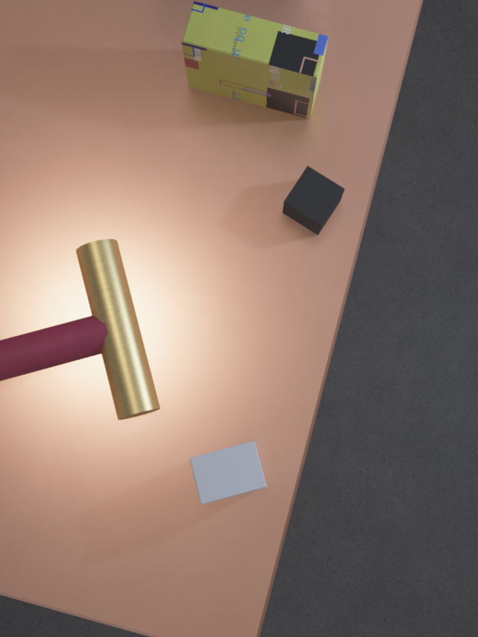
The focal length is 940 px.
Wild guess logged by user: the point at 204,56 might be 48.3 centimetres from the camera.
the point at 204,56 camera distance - 57.1 centimetres
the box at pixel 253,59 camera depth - 55.6 centimetres
